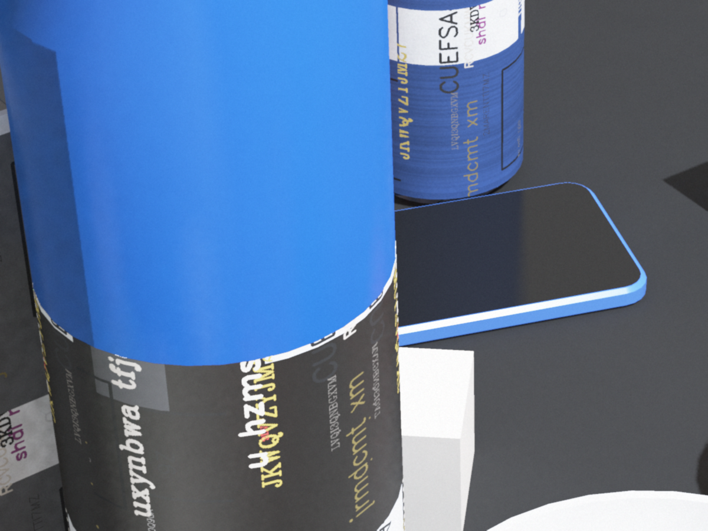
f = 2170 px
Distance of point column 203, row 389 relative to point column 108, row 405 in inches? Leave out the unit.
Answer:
1
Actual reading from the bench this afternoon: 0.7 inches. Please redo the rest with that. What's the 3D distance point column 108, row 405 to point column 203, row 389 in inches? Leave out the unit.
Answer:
0.7
